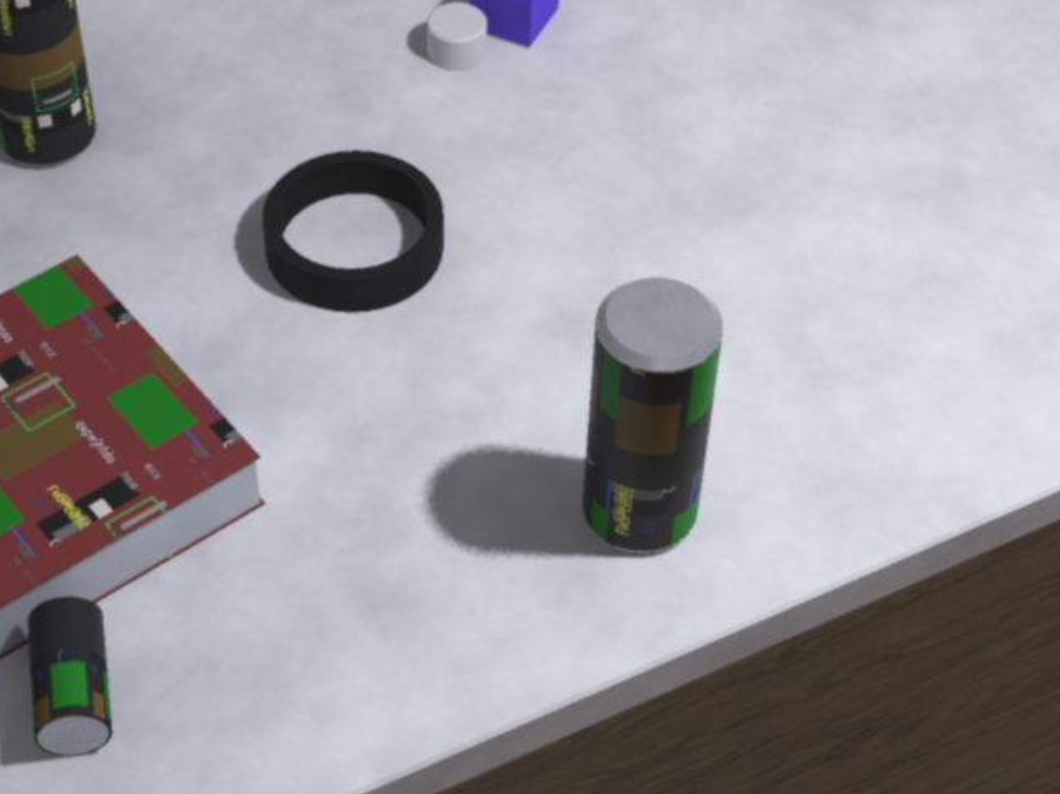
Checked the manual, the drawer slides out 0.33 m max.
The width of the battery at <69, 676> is 0.032 m.
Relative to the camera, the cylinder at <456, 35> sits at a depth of 1.226 m.
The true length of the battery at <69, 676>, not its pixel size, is 0.068 m.
